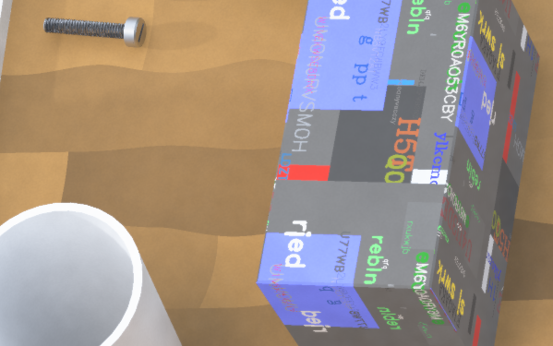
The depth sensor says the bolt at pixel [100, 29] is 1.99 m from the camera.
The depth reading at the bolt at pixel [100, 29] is 1.99 m.
